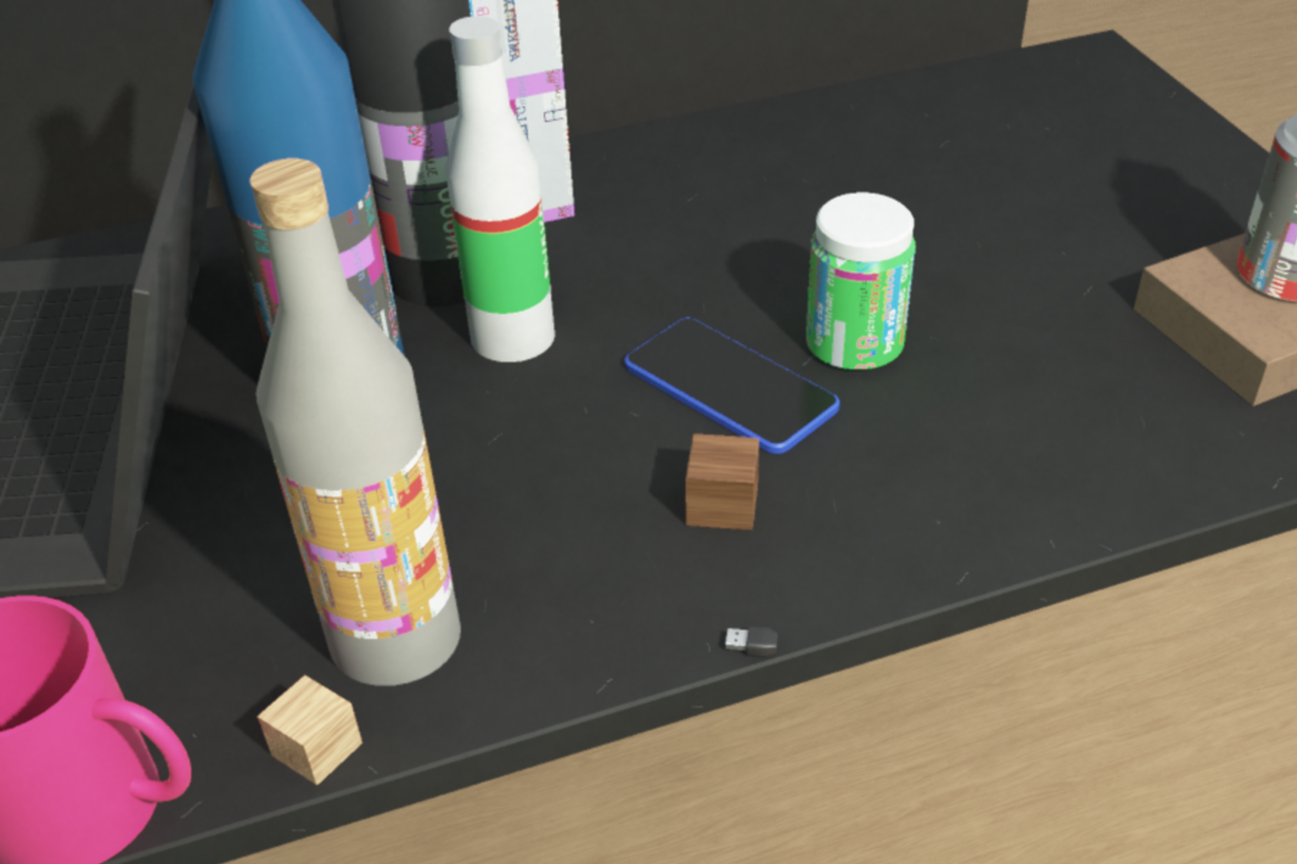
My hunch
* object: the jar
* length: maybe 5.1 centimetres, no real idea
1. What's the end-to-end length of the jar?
roughly 11.8 centimetres
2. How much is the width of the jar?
roughly 6.8 centimetres
